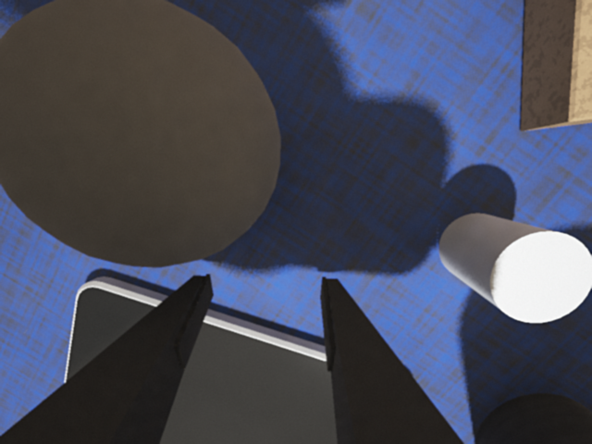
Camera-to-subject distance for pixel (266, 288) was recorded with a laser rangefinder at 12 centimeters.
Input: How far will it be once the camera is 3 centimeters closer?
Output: 9 centimeters
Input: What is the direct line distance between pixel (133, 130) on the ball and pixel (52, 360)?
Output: 16 centimeters
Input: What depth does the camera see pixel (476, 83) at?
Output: 9.8 centimeters
